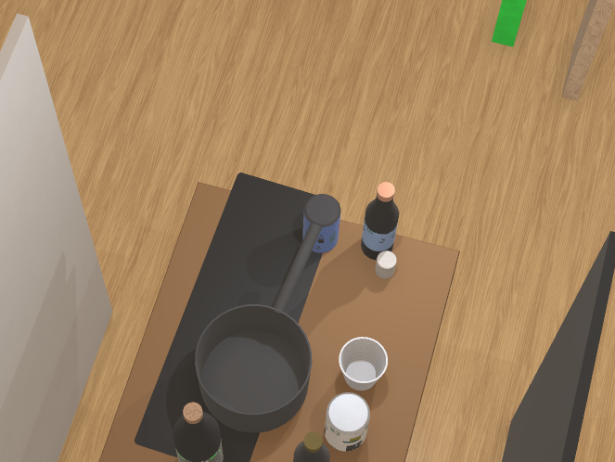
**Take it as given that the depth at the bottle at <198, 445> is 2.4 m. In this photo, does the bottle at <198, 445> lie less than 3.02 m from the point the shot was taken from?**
Yes.

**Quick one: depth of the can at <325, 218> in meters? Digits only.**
2.69

